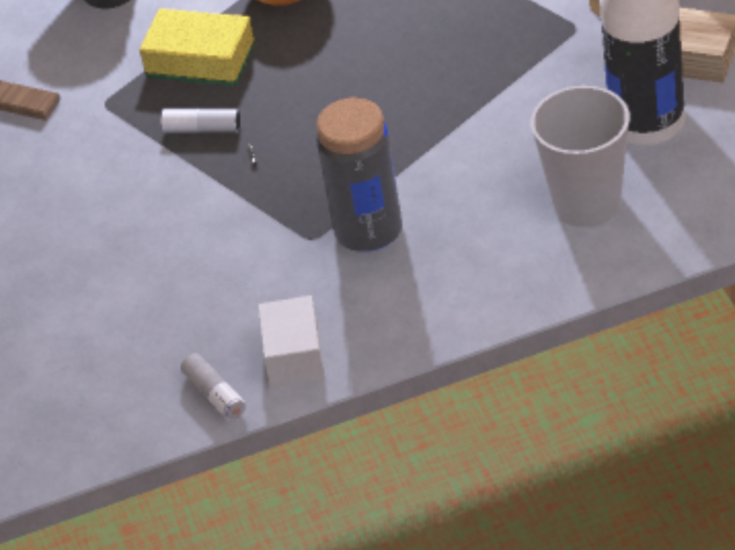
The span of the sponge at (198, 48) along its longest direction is 0.1 metres.
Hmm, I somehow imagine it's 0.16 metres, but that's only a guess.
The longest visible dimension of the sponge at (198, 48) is 0.1 metres.
